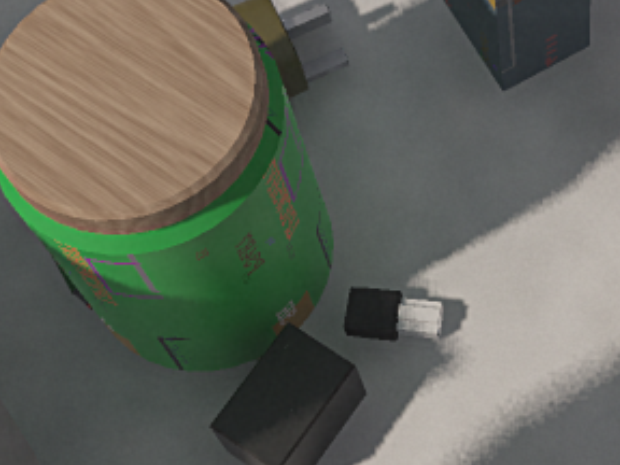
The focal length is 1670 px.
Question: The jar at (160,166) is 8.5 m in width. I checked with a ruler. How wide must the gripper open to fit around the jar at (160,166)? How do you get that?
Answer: 8.5 m can't be right, so I'll go by the picture.
Distance ≈ 50.7 cm
Opposite edges: (54, 255), (280, 79)
Size in pixels = √((280 − 54)² + (255 − 79)²) = 286 px
Real size = distance × size in pixels / focal length = 50.7 × 286 / 1670 = 8.7 cm
